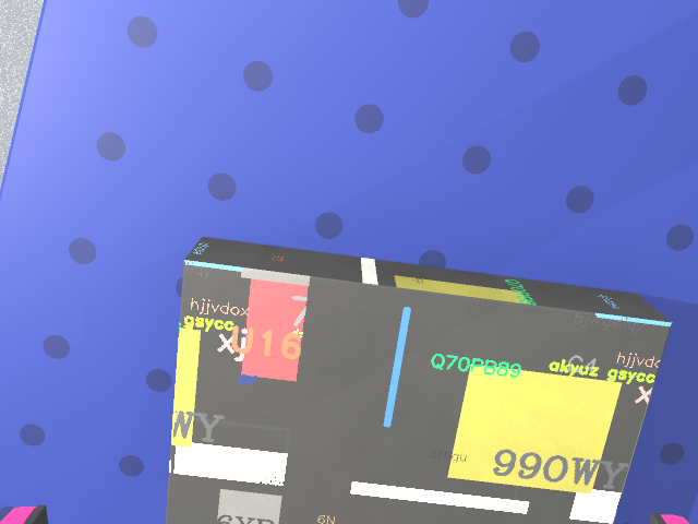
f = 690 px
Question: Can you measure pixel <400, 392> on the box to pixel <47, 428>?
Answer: 16.9 centimetres

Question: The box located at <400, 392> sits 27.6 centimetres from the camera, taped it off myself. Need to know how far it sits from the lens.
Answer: From what you told me, 27.6 centimetres.

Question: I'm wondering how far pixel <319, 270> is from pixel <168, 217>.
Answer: 7.1 centimetres

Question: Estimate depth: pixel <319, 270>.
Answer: 27.1 centimetres from the camera.

